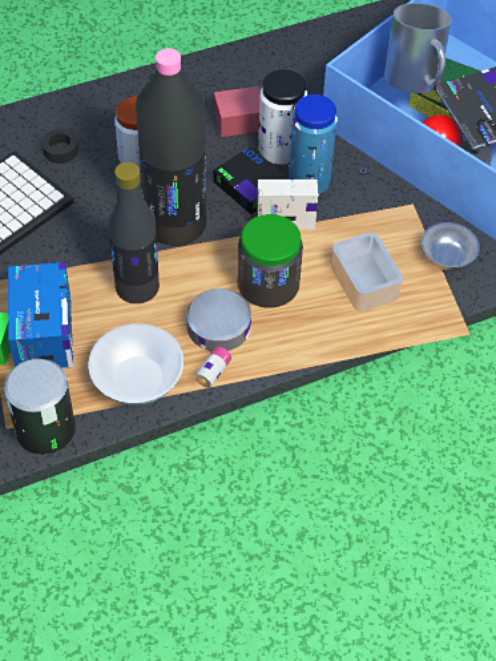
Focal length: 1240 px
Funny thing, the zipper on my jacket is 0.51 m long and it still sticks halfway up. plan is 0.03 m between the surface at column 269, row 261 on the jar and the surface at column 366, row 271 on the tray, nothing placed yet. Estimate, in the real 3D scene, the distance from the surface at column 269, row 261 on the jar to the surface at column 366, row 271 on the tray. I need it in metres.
0.18
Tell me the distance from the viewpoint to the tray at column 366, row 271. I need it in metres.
1.71
